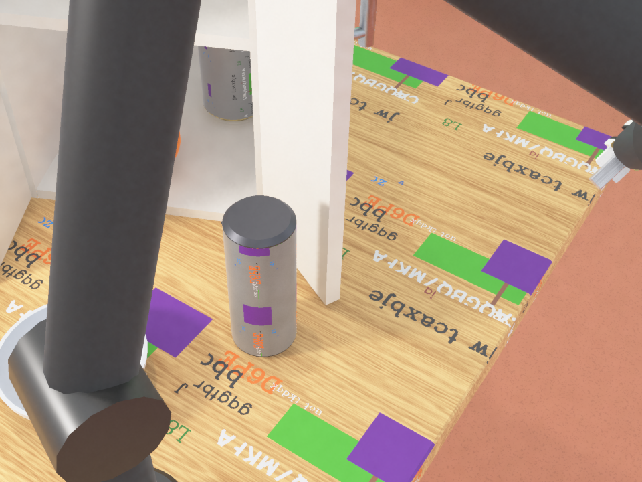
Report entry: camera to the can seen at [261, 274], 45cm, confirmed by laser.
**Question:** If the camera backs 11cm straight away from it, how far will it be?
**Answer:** 56cm

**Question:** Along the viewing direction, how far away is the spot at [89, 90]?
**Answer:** 24cm

